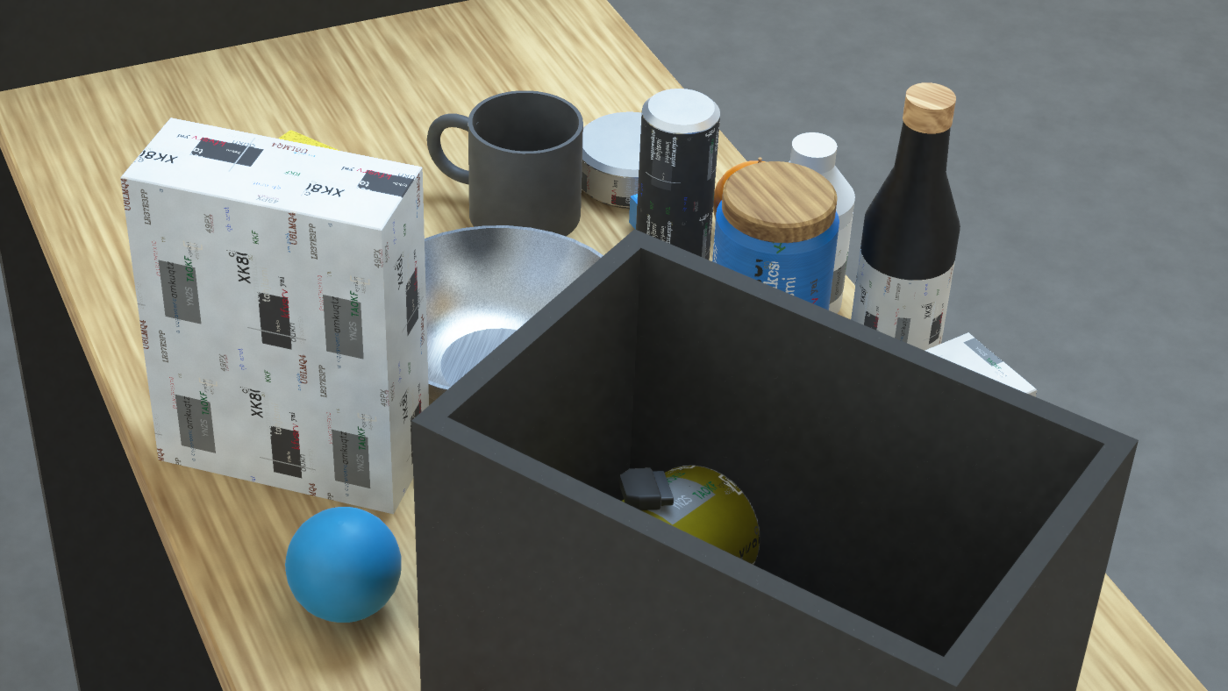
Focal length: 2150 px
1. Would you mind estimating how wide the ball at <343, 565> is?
approximately 6.6cm
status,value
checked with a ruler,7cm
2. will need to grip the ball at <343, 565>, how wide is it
7cm
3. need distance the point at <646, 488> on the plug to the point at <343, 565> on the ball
approximately 20.3cm
